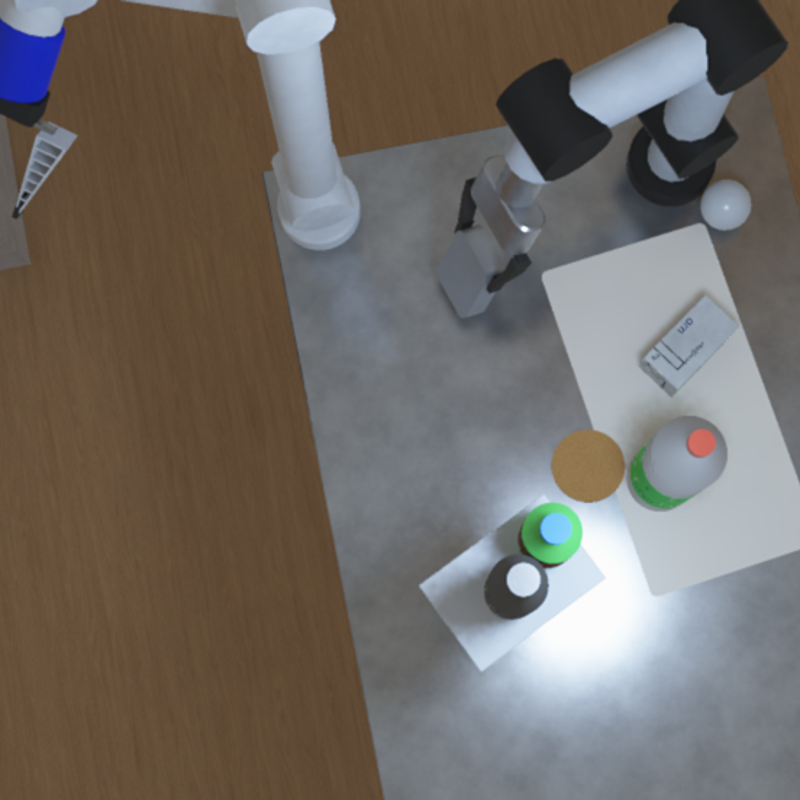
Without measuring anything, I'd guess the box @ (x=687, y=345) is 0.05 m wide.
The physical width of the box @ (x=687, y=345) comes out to 0.06 m.
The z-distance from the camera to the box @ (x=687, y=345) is 1.83 m.
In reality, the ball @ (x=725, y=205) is 0.06 m wide.
